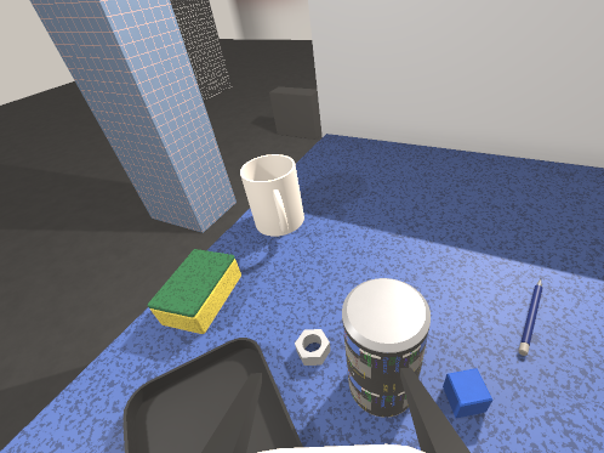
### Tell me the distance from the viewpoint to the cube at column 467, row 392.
26.6 centimetres.

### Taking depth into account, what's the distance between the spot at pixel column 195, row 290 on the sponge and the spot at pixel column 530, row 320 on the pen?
37.5 centimetres.

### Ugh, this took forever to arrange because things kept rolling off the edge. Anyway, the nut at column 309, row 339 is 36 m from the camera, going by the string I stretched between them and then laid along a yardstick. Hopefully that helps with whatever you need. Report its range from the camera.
That 36 m doesn't fit this picture. I'd estimate 35.5 centimetres.

